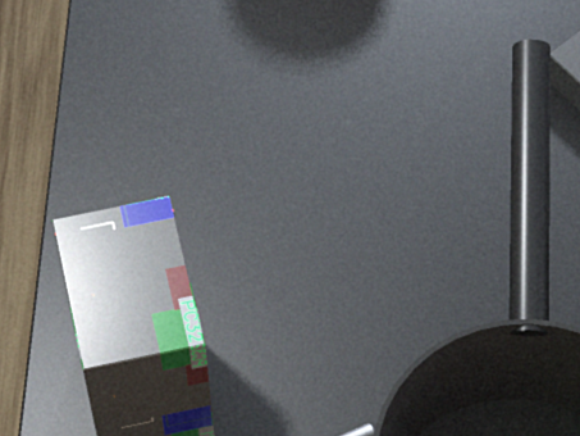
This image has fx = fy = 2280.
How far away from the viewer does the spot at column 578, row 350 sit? around 126.1 cm
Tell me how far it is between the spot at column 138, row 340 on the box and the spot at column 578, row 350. around 25.2 cm
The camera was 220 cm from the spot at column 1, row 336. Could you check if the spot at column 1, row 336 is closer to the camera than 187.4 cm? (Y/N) N
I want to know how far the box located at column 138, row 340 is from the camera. around 117.7 cm
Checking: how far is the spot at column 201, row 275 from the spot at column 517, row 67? around 23 cm
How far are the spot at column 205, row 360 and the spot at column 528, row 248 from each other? around 19.8 cm
